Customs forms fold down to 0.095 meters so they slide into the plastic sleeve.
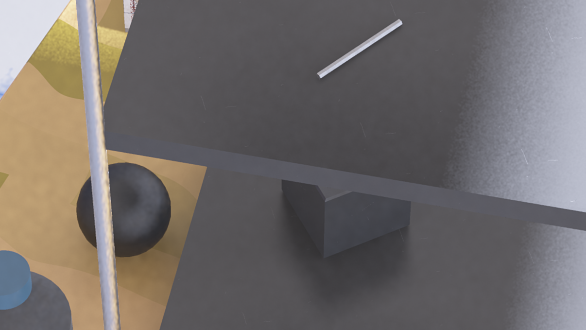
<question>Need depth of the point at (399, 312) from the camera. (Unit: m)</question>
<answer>1.62 meters</answer>
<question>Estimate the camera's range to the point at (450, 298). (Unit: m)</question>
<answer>1.63 meters</answer>
